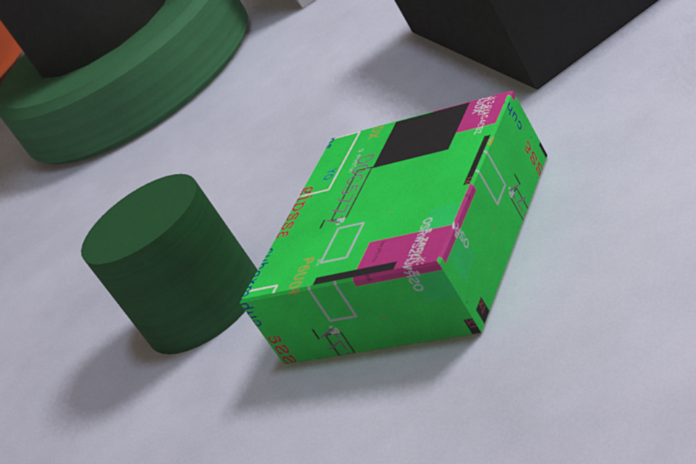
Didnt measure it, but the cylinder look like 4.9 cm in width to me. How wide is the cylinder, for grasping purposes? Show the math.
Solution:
Distance: about 47.2 cm
Edge pixels: (118, 305), (226, 224)
Apparent size = sqrt((226 - 118)^2 + (305 - 224)^2) = 135 px
Focal length: about 1380 px
Real size = distance * apparent size / focal length = 47.2 * 135 / 1380 = 4.6 cm
